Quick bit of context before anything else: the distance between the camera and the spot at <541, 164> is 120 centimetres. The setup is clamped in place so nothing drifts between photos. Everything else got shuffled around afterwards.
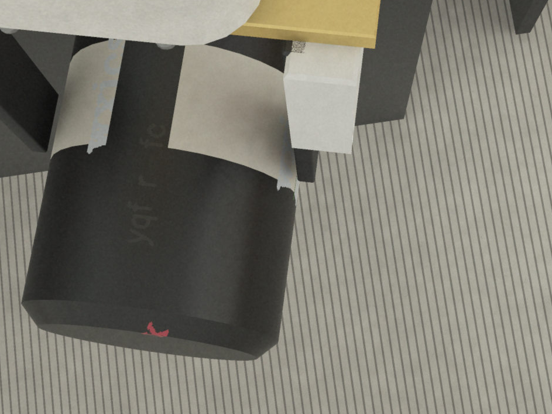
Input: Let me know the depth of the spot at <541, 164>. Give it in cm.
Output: 120 centimetres.
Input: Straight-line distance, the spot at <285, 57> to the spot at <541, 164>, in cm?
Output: 106.7 centimetres.
